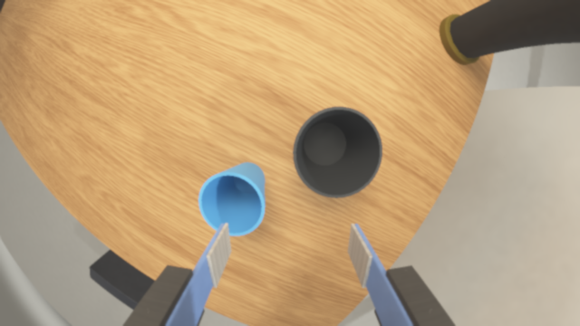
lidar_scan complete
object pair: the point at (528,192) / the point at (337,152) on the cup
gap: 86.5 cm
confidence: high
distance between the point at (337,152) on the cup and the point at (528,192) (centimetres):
86.5
